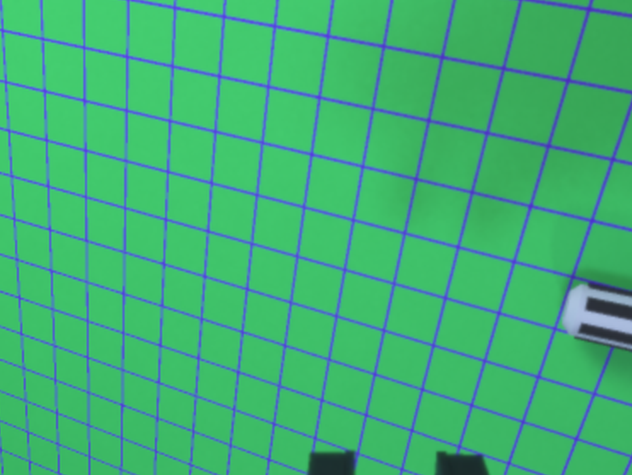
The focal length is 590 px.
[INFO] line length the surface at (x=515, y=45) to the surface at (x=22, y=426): 31.1 cm
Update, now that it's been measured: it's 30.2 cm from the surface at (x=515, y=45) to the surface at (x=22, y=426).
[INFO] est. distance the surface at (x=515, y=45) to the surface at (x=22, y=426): 30.2 cm
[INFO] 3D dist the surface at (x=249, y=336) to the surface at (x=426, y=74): 12.6 cm
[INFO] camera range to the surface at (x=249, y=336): 25 cm
